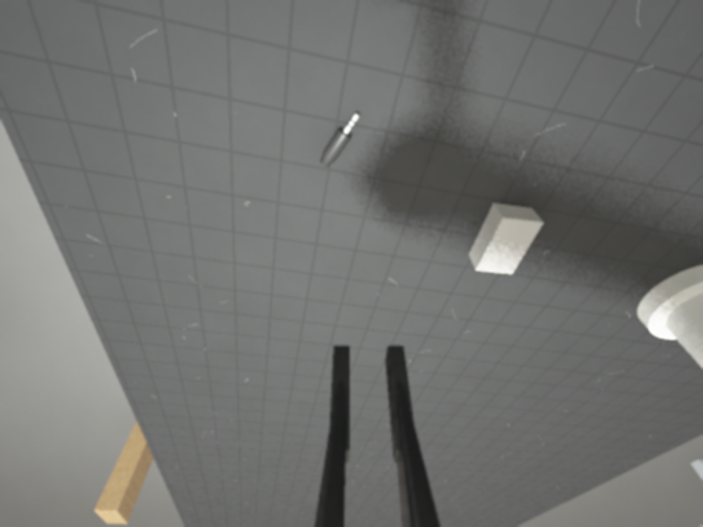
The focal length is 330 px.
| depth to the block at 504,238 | 256 millimetres |
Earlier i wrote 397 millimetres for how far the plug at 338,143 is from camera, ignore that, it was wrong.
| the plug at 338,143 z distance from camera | 219 millimetres |
